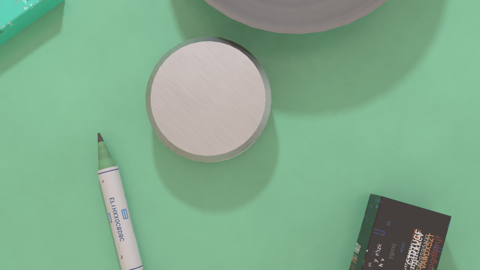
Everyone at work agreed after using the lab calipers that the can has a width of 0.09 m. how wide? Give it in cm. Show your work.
True span = 9.0 cm (from the question)
Answer: 9.0 cm
